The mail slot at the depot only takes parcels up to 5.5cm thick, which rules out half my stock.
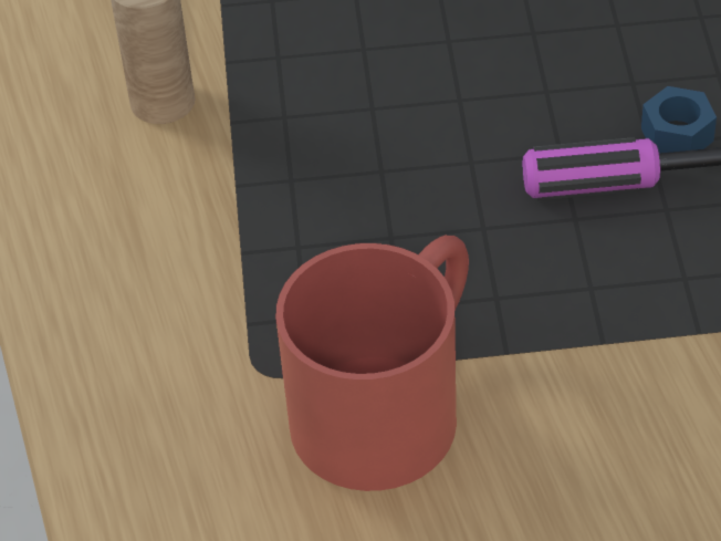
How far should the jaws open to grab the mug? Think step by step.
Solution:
Distance from the camera ≈ 86.0 cm
Edge pixels: (282, 363), (455, 363)
Span in pixels = 455 - 282 = 173 px
Focal length ≈ 2050 px
Real span = distance from the camera · span in pixels / focal length = 86.0 · 173 / 2050 = 7.3 cm
